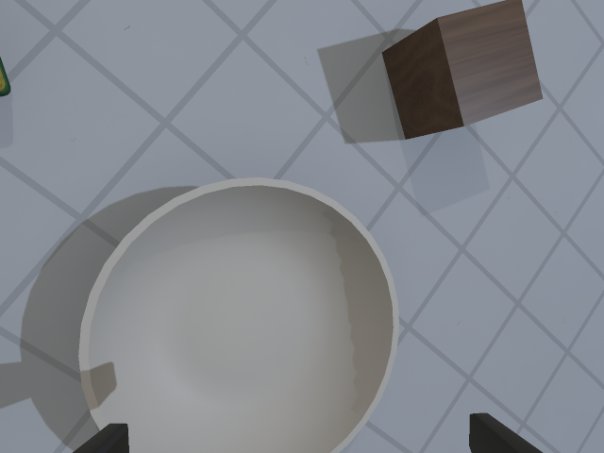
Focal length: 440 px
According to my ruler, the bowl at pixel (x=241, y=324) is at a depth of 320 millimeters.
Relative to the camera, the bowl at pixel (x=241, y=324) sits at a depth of 320 millimeters.
